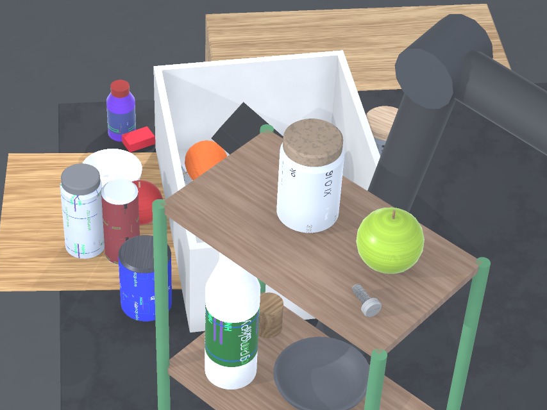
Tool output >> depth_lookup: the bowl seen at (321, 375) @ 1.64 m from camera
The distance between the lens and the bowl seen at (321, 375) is 1.64 m.
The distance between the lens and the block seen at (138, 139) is 2.3 m.
